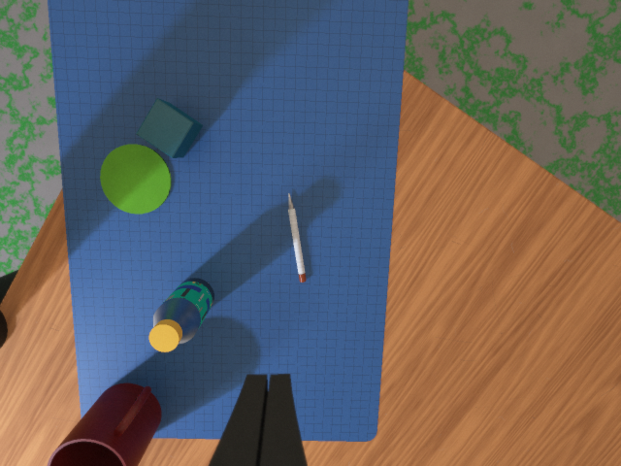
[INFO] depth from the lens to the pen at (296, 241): 52 cm
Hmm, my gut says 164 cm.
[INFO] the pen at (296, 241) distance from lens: 52 cm
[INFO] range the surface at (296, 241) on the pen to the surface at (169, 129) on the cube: 20 cm
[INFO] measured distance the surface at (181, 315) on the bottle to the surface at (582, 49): 137 cm
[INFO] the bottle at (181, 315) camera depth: 44 cm
